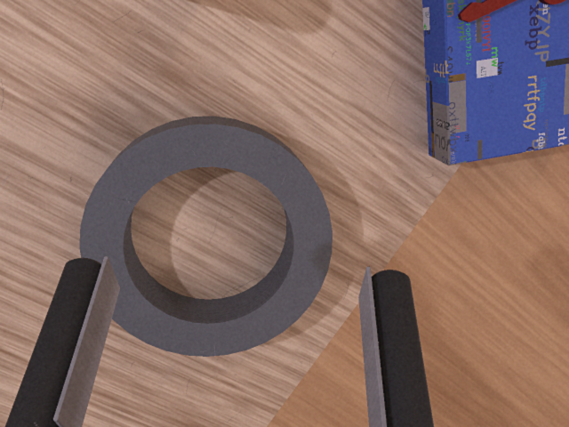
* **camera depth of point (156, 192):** 0.242 m
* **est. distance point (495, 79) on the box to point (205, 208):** 0.144 m
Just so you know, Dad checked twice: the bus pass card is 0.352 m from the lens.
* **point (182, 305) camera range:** 0.252 m
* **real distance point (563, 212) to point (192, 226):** 0.198 m
